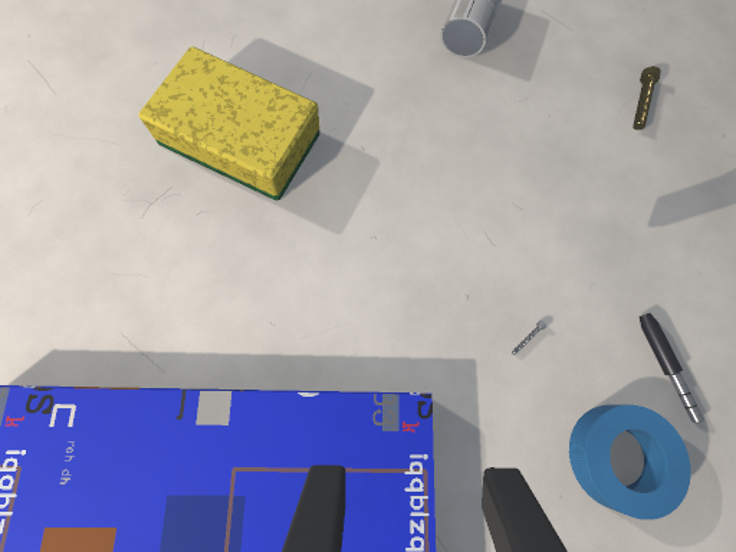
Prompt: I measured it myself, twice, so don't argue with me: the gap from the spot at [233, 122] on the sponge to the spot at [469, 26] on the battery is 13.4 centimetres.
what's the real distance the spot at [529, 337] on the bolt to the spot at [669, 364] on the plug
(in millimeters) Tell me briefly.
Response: 64 mm

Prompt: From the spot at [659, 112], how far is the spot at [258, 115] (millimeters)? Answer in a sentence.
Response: I get 223 mm.

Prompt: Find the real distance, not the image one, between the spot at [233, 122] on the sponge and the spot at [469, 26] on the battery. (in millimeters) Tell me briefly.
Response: Straight line: 134 mm.

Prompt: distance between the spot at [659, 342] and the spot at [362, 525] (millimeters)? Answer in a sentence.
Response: It comes to 156 mm.

